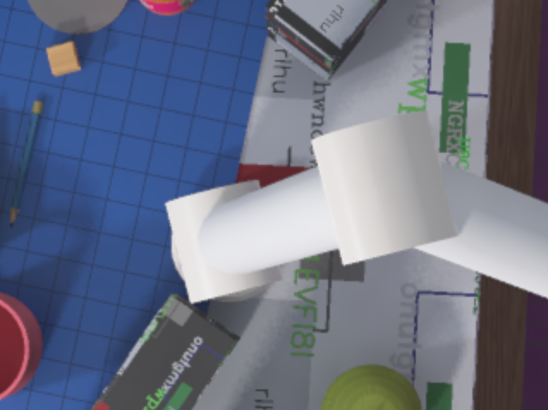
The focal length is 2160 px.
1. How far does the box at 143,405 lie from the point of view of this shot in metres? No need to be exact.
The box at 143,405 is at a depth of 1.7 metres.
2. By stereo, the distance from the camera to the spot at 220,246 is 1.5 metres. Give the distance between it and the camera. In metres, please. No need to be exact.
Relative to the camera, the spot at 220,246 sits at a depth of 1.5 metres.
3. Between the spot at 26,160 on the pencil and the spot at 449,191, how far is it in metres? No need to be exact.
Measured in 3D, the distance from the spot at 26,160 on the pencil to the spot at 449,191 is 0.6 metres.
